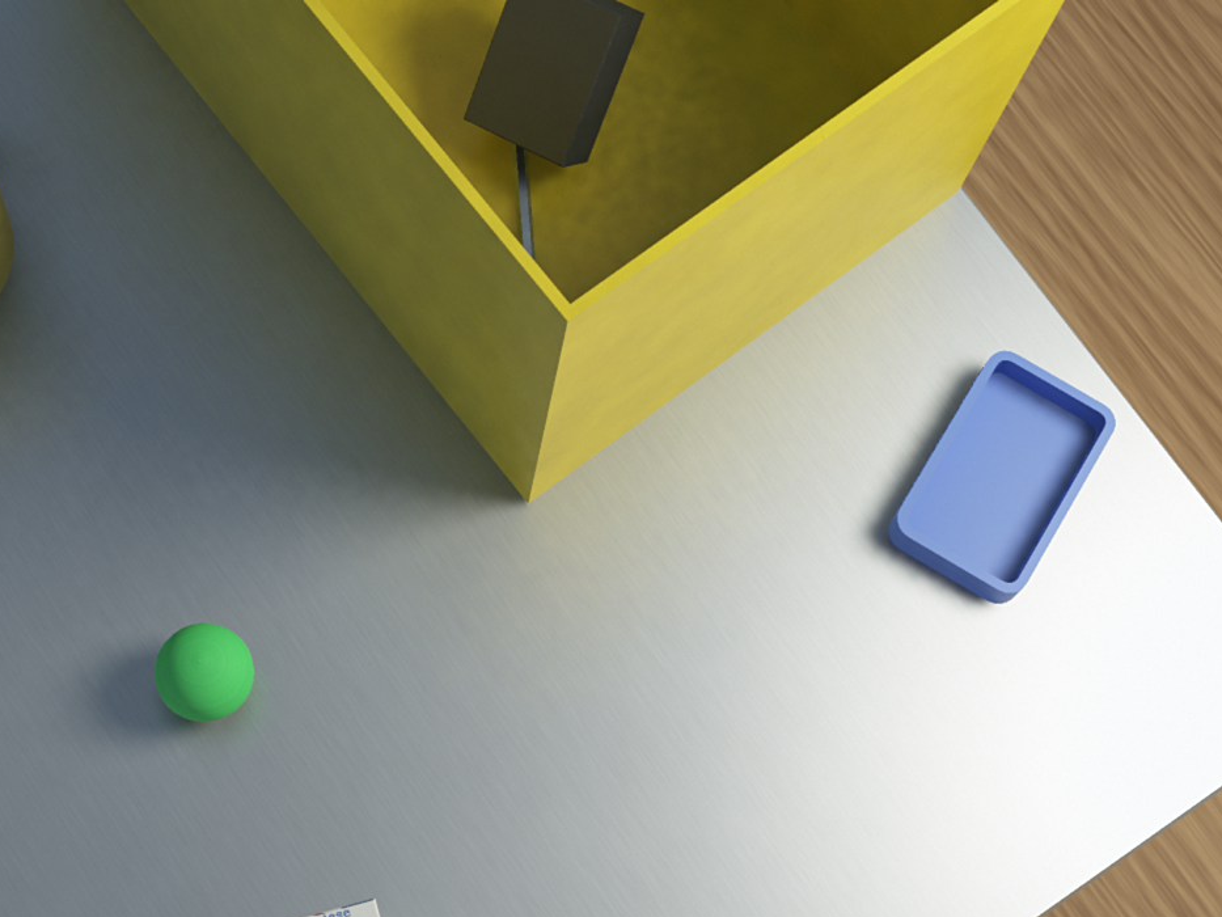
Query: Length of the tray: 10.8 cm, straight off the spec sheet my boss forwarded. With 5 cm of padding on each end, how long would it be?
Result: 20.8 cm
